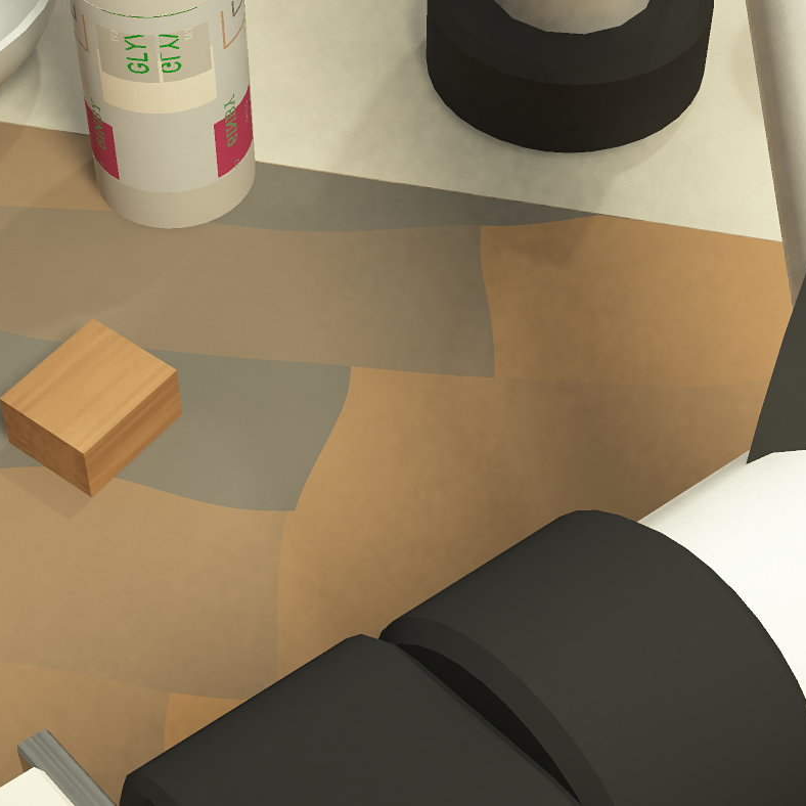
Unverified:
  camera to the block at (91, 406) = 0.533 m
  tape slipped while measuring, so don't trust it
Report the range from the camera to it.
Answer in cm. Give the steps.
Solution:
True size ~ 4.2 cm
Endpoints: (34, 458), (148, 353)
Size in pixels = sqrt((148 - 34)**2 + (458 - 353)**2) = 155 px
Focal length ~ 2090 px
Depth = focal length * true size / size in pixels = 2090 * 4.2 / 155 = 56.6 cm
